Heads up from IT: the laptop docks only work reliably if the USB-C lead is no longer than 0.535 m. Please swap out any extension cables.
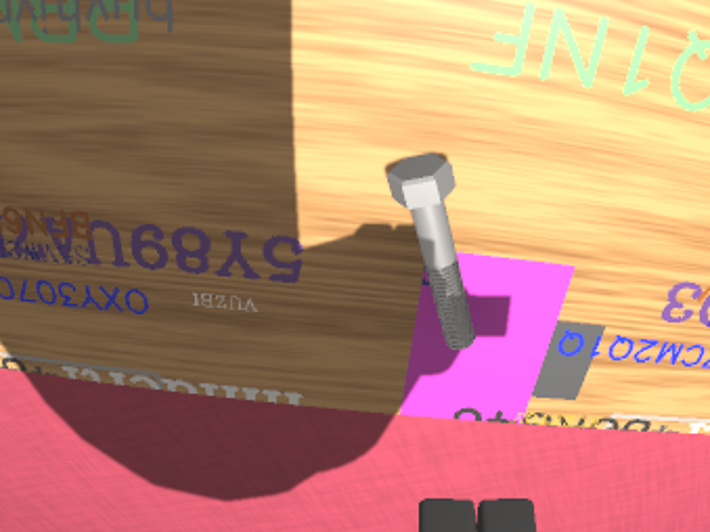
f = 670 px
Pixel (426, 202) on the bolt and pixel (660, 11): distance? ~0.098 m
